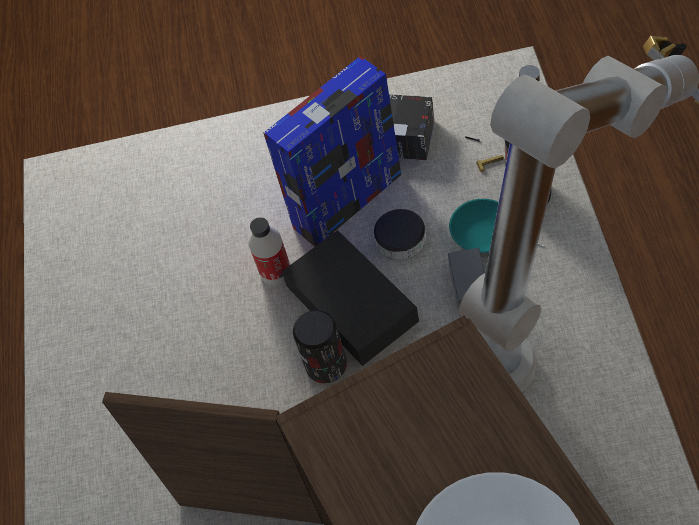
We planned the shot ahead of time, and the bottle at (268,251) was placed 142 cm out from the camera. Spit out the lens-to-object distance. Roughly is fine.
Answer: 142 cm
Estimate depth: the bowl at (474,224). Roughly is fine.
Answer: 149 cm
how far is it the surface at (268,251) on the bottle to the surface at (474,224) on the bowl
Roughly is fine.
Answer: 29 cm
